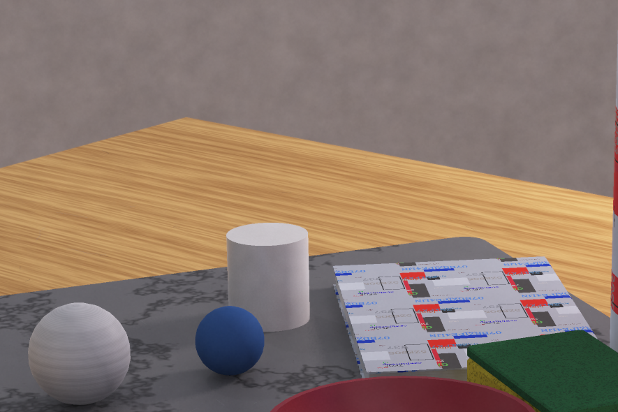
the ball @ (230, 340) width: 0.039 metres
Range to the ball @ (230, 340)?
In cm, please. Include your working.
Real size = 3.9 cm (as stated)
Opposite edges: (196, 334), (263, 347)
Size in pixels = √((263 − 196)² + (347 − 334)²) = 68 px
Focal length ≈ 2210 px
Distance = focal length × real size ÷ size in pixels = 2210 × 3.9 ÷ 68 = 126.8 cm
